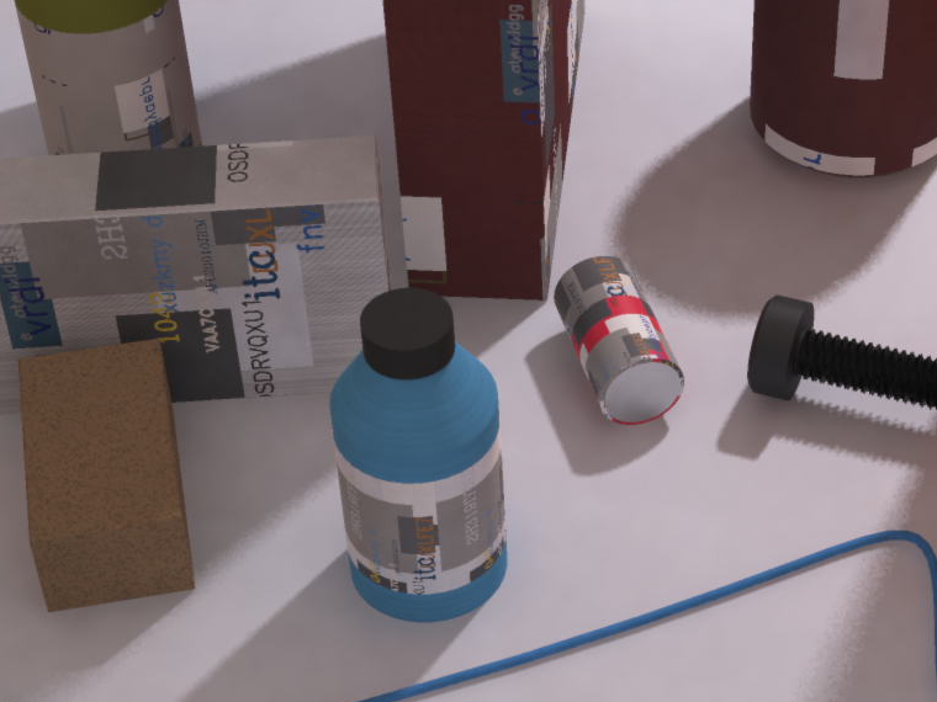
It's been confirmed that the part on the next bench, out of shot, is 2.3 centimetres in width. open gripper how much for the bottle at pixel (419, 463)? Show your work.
Distance ≈ 80.3 cm
Opposite edges: (336, 461), (501, 448)
Apparent span = √((501 - 336)² + (461 - 448)²) = 166 px
Focal length ≈ 2420 px
True span = distance × apparent span / focal length = 80.3 × 166 / 2420 = 5.5 cm
